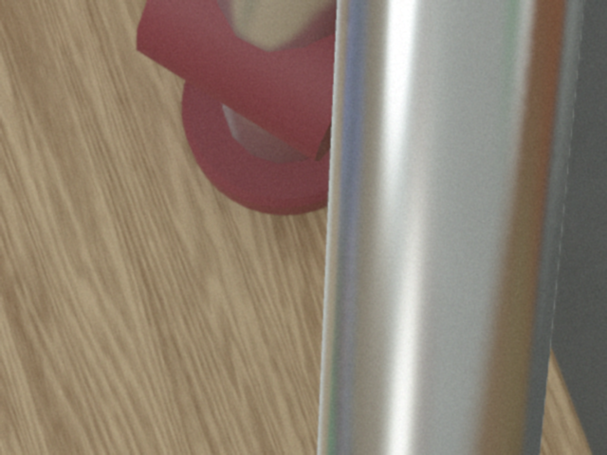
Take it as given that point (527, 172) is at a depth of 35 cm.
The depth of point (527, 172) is 35 cm.
